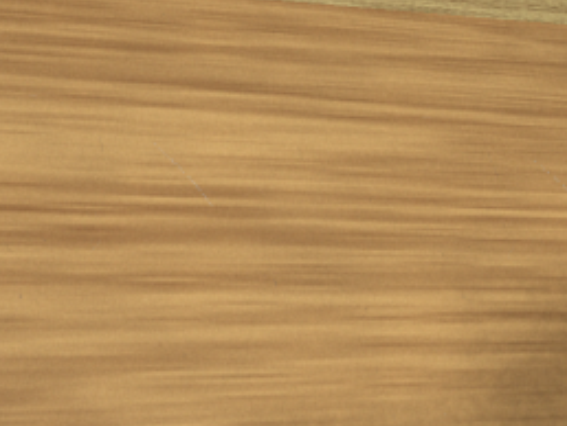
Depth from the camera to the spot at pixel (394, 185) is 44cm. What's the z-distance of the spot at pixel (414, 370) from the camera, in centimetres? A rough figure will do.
The depth is 39cm.
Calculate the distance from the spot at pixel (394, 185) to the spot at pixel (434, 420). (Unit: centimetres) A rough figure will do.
I get 11cm.
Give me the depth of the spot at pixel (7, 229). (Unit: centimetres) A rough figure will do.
39cm from the camera.
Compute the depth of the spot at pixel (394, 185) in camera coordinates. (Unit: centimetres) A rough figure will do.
44cm, as you mentioned.
